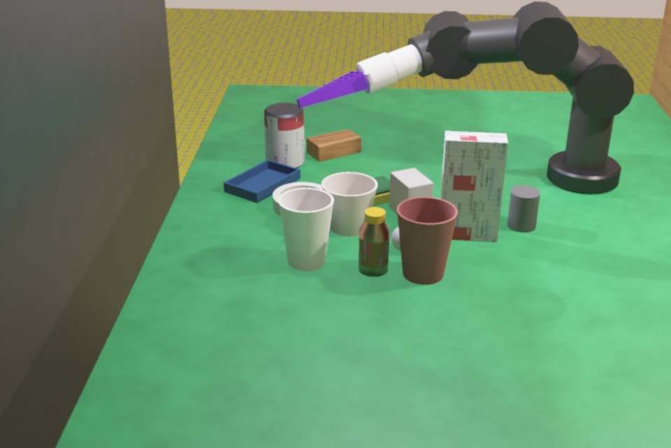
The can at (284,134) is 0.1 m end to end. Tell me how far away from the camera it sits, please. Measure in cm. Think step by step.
True size = 10.0 cm (as stated)
Endpoints: (283, 103), (284, 164)
Size in the image = sqrt((284 - 283)^2 + (164 - 103)^2) = 61 px
Focal length: about 880 px
Distance from the camera = focal length * true size / size in the image = 880 * 10.0 / 61 = 144.3 cm
